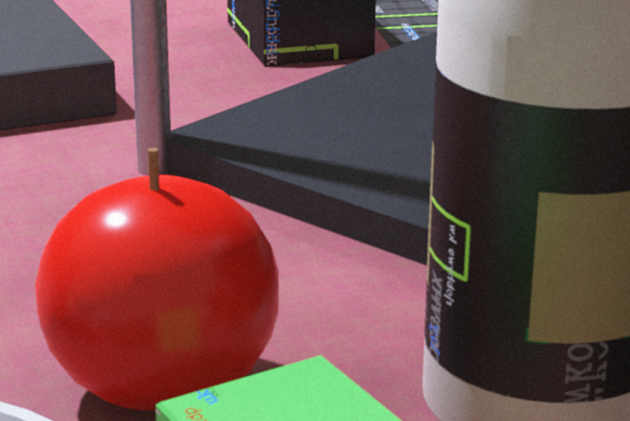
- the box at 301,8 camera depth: 24.1 in
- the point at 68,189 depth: 19.5 in
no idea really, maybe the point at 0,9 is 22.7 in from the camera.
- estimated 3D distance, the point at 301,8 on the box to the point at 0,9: 5 in
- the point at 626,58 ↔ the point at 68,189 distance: 9.4 in
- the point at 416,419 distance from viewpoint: 14.3 in
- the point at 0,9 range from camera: 24.2 in
